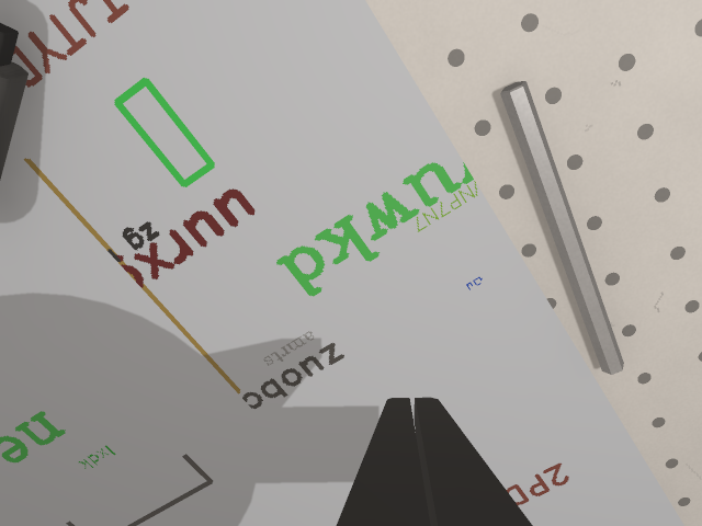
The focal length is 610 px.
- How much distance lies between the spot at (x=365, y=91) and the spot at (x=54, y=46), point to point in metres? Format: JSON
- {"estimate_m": 0.063}
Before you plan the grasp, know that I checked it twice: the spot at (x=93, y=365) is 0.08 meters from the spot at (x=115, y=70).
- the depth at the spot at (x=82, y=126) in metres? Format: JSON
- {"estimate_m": 0.141}
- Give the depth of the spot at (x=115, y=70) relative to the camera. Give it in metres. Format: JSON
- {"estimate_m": 0.136}
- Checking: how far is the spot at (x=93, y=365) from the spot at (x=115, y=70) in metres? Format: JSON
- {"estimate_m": 0.08}
